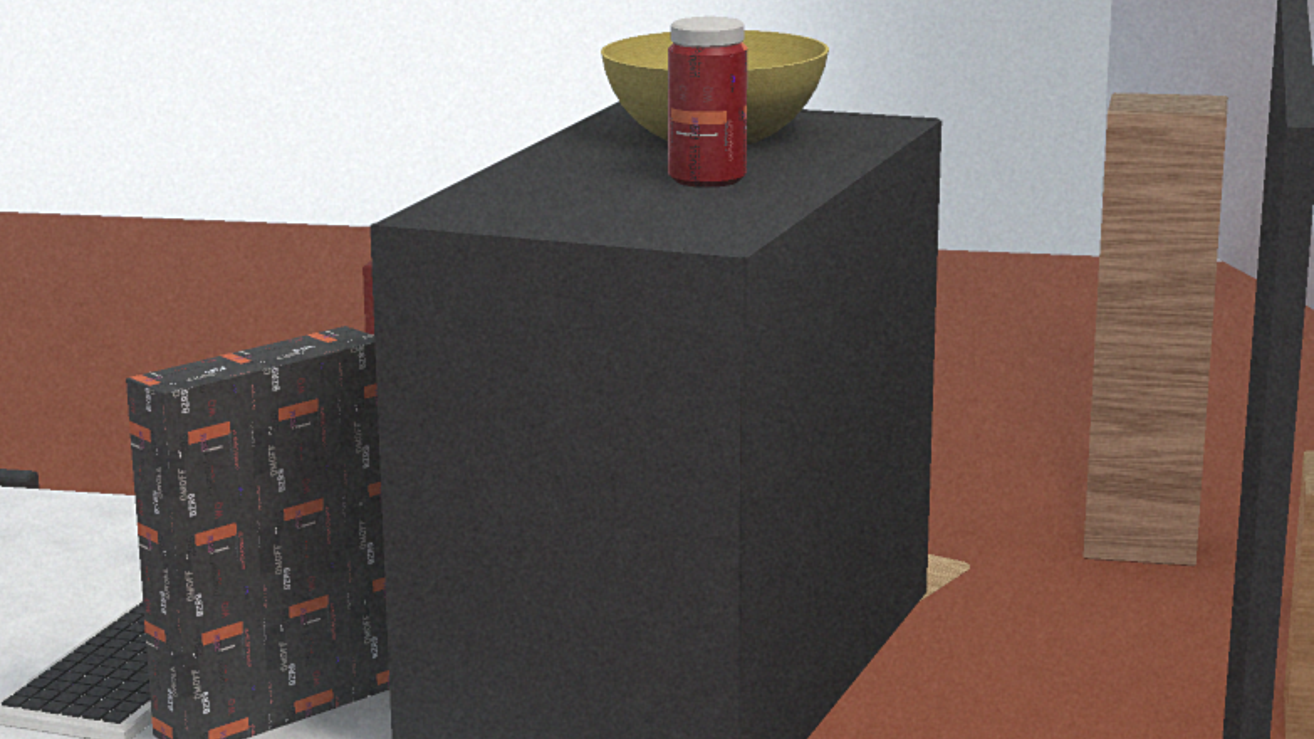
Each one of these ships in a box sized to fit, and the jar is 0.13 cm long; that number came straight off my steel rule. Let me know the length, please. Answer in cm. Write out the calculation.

0.13 cm can't be right, so I'll go by the picture.
Distance: about 203.6 cm
Edge pixels: (707, 17), (707, 187)
Size in pixels = 187 - 17 = 170 px
Focal length: about 2680 px
Physical size = distance * size in pixels / focal length = 203.6 * 170 / 2680 = 12.9 cm
